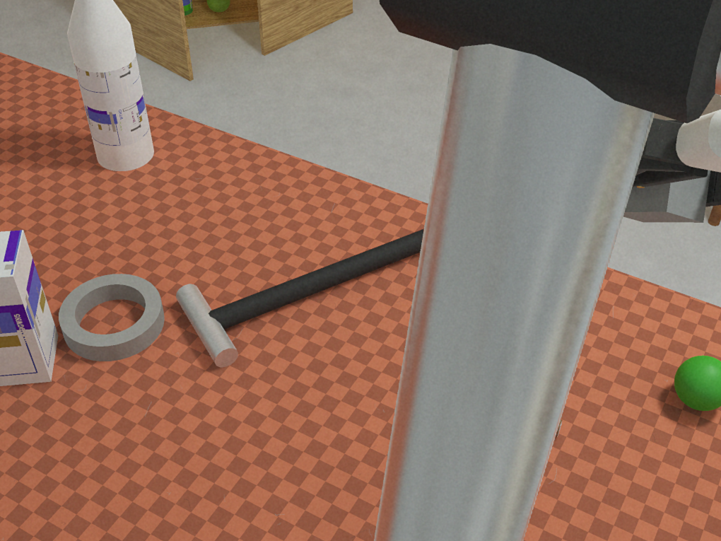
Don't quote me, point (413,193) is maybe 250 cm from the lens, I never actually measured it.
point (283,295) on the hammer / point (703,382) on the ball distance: 44.6 cm
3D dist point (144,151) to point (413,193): 121.7 cm
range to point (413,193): 235.8 cm
